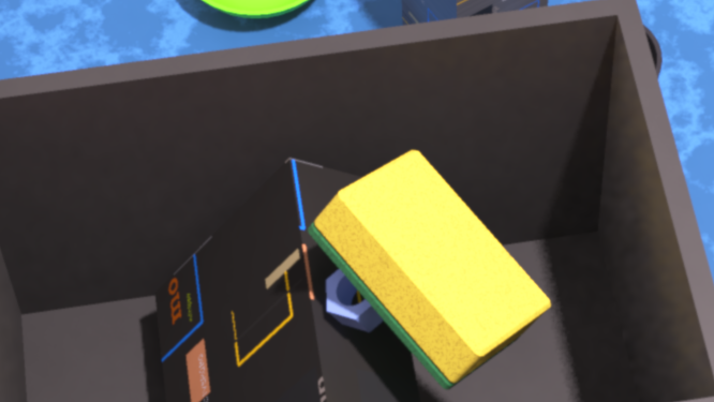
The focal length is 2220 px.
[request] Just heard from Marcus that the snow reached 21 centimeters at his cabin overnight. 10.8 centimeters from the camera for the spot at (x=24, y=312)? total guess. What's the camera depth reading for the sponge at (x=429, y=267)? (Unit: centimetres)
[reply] around 112.1 centimeters
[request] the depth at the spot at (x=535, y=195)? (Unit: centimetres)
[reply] around 132.5 centimeters
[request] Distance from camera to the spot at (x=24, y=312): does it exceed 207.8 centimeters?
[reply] nope
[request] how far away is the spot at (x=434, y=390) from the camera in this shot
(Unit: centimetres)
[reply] around 131.3 centimeters
